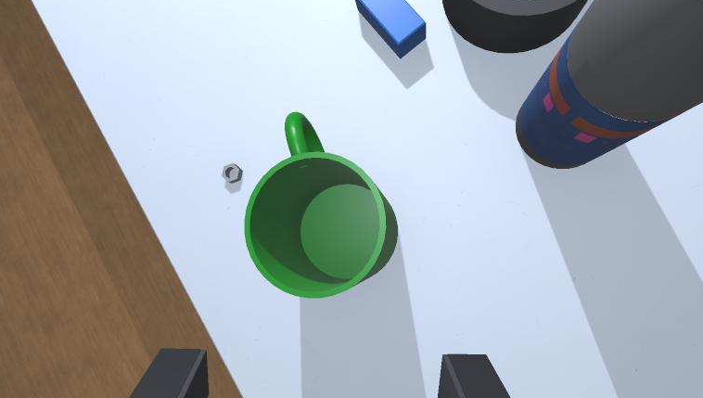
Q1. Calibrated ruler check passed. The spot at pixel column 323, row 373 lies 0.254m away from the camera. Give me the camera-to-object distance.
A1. 0.254m.

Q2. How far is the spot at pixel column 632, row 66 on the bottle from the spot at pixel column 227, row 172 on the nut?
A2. 0.226m.

